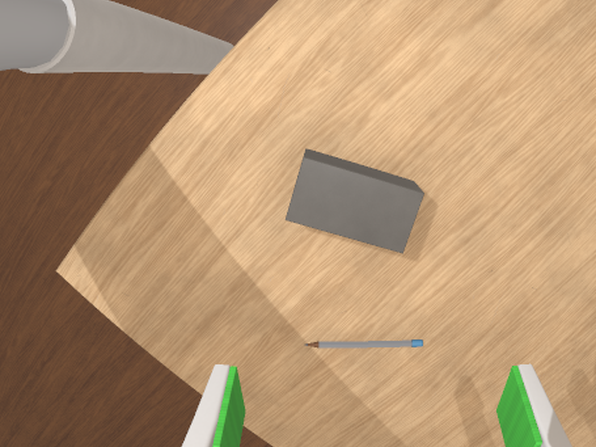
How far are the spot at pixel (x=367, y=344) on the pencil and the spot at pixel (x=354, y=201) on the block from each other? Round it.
Around 17 centimeters.

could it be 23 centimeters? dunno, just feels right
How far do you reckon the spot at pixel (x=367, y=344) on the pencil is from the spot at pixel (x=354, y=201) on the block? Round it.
Around 17 centimeters.

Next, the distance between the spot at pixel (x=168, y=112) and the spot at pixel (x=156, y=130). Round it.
Around 6 centimeters.

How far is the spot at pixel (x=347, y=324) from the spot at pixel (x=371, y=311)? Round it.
Around 3 centimeters.

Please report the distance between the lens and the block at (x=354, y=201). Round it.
Around 40 centimeters.

